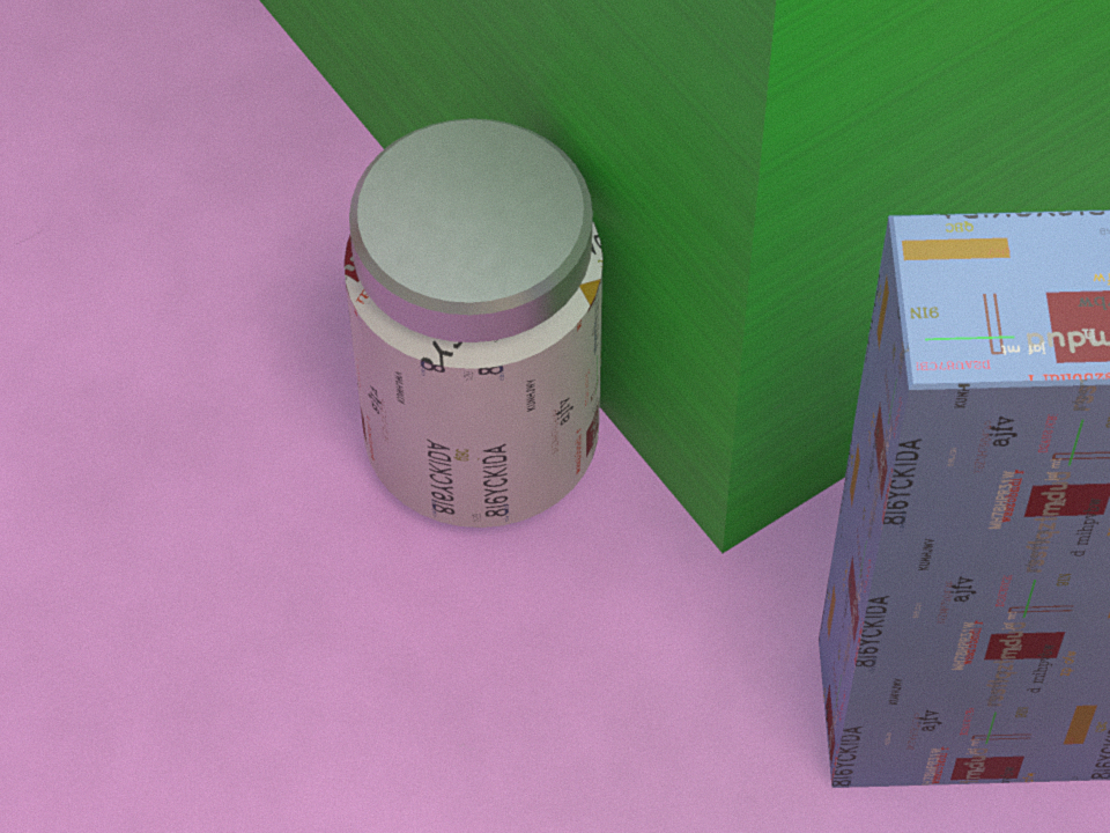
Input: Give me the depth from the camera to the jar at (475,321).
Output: Roughly 0.611 metres.
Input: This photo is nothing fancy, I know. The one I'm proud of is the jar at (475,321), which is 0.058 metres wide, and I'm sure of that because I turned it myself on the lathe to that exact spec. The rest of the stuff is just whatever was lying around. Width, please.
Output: It's 0.058 metres.
